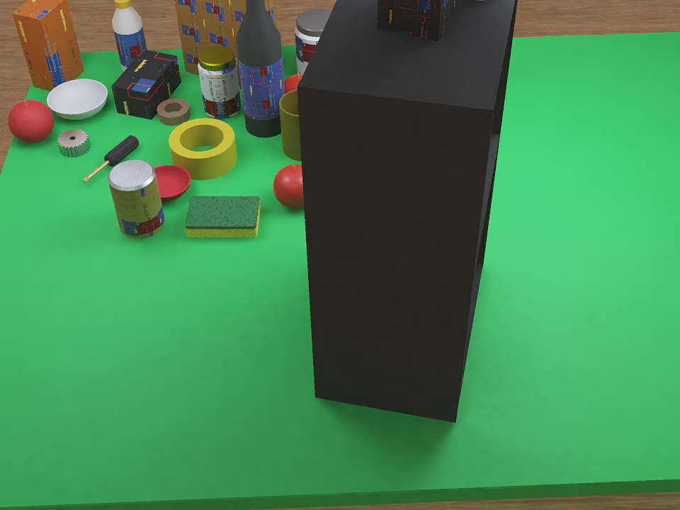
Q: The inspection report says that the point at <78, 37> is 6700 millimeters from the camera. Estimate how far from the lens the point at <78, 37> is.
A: 6700 millimeters
